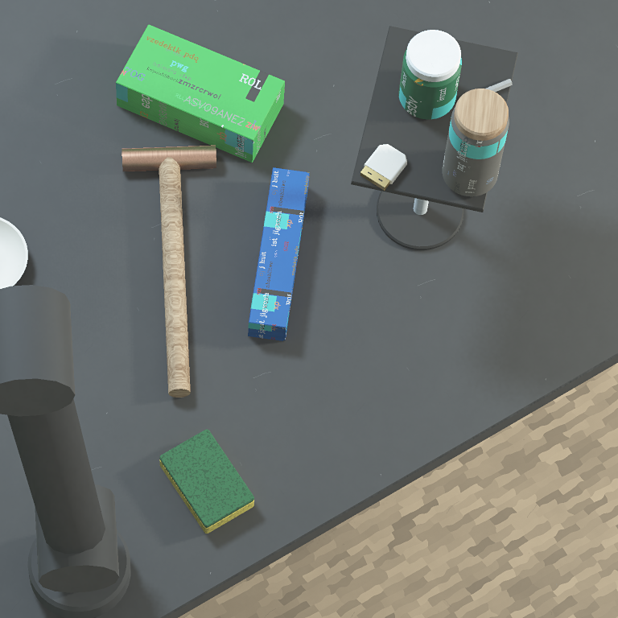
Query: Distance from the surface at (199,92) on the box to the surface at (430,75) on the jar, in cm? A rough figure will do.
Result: 39
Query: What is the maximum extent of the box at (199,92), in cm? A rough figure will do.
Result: 19
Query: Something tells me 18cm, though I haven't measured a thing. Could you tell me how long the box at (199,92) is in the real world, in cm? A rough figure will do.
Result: 19
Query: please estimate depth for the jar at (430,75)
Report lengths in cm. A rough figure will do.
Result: 301
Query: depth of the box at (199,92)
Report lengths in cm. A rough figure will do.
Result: 331
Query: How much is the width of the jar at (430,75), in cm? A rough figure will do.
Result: 6
